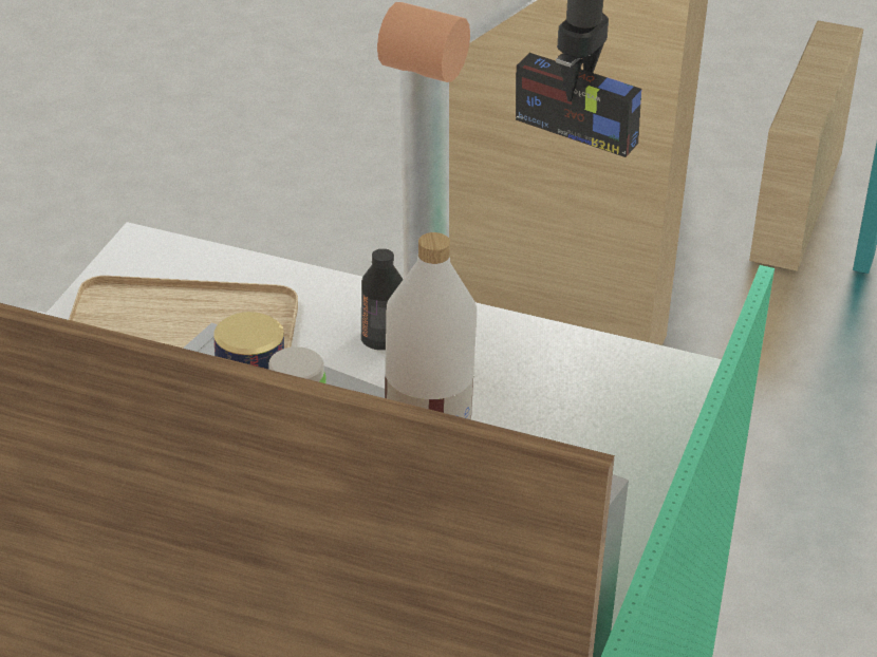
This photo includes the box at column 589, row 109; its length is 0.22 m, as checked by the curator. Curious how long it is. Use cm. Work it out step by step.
Actual size = 22.0 cm (from the question)
Answer: 22.0 cm
